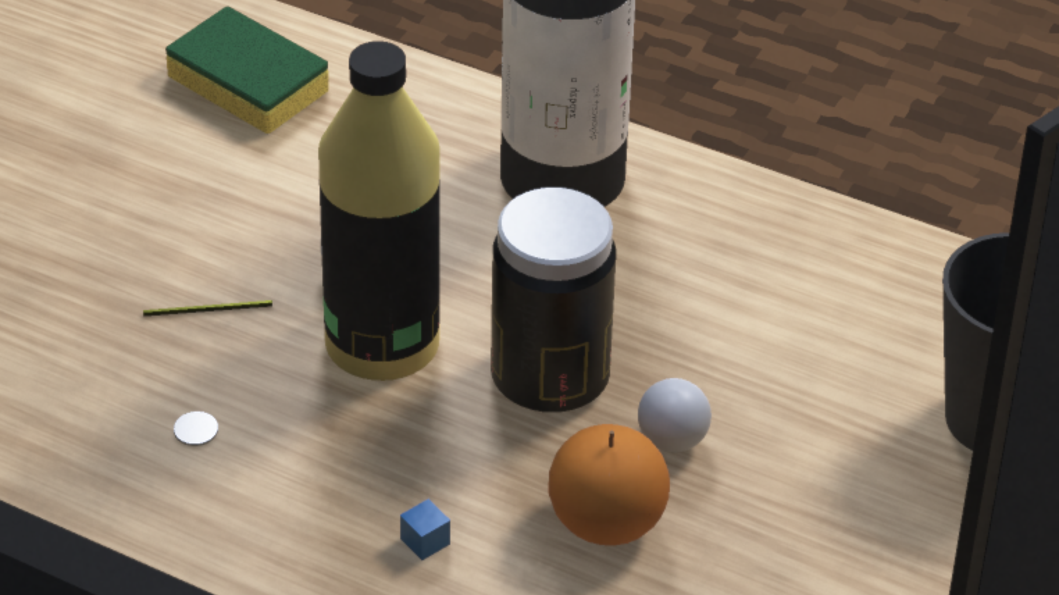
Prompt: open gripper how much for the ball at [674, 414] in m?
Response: roughly 0.04 m

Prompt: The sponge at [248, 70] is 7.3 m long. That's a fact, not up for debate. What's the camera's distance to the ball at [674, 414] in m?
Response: The depth is 1.55 m.

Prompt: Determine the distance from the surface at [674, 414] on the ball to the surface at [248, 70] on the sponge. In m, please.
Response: ~0.39 m

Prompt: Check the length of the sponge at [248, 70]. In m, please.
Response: That 7.3 m doesn't fit this picture. I'd estimate 0.09 m.

